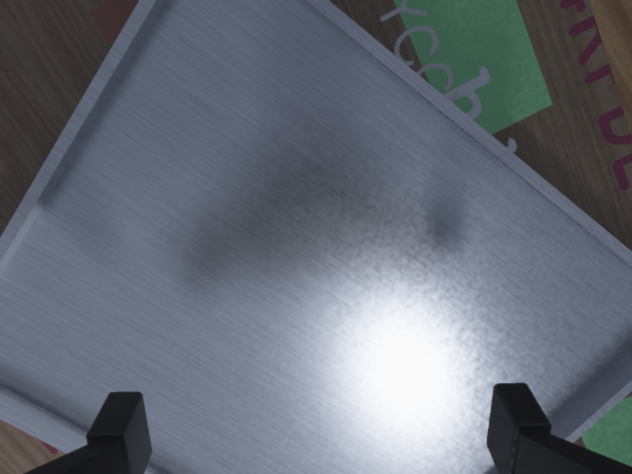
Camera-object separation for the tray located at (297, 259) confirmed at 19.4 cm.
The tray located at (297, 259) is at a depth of 19.4 cm.
